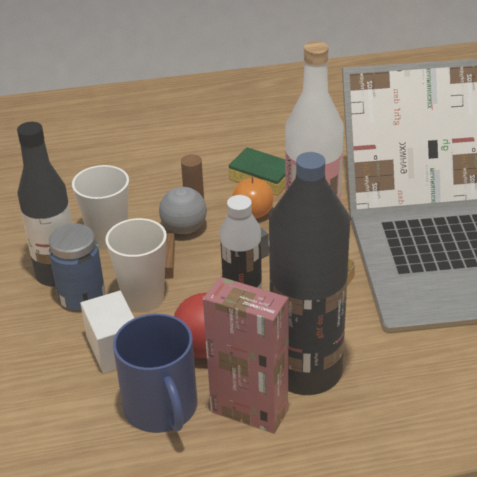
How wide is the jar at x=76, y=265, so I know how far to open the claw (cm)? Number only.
6
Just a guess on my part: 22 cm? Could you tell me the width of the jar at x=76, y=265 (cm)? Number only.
6
